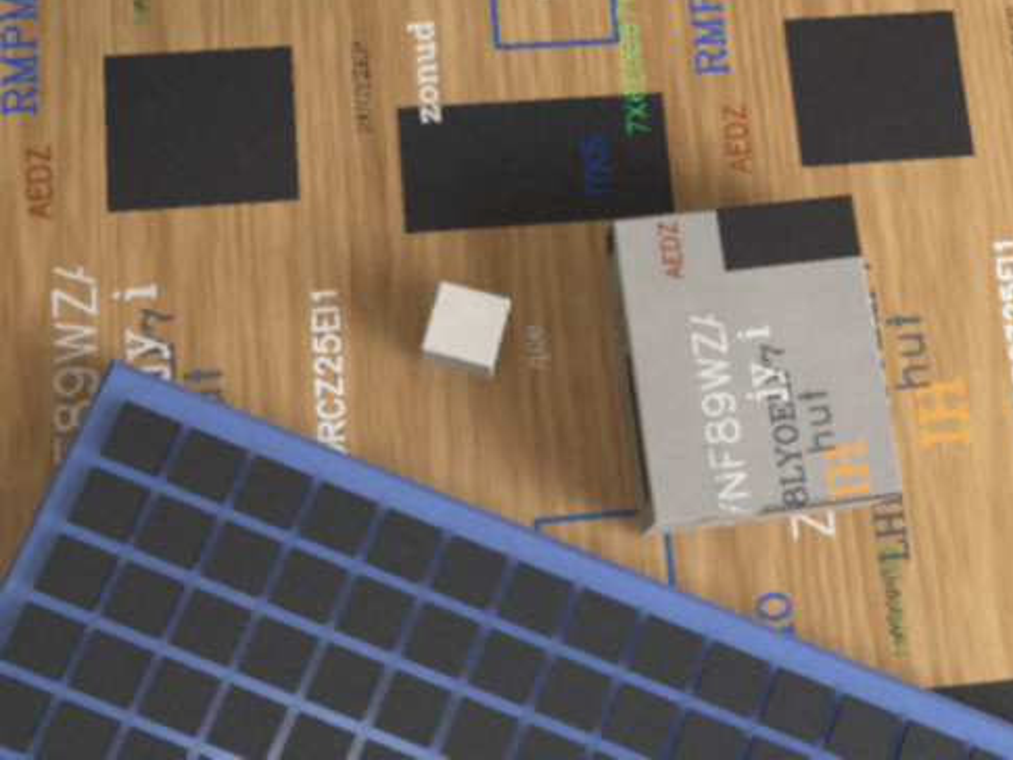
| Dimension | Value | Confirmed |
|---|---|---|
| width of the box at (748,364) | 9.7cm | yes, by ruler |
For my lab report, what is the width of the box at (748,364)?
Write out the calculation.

True size = 9.7 cm (given)
Answer: 9.7 cm
